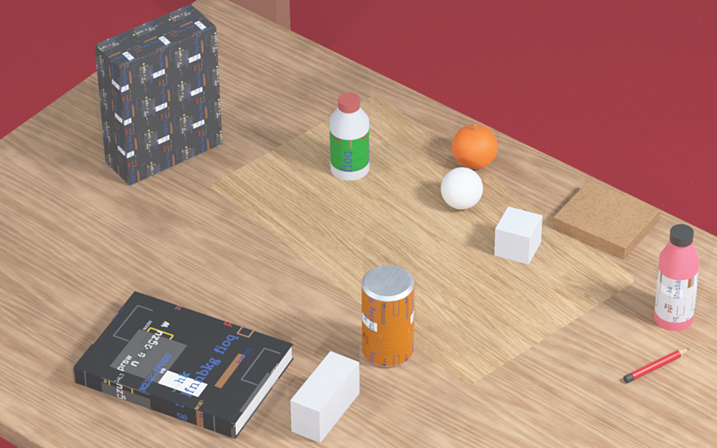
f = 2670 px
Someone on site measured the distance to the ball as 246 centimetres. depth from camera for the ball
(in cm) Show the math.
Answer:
Distance = 246.0 cm (as stated)
So the depth is 246.0 cm.
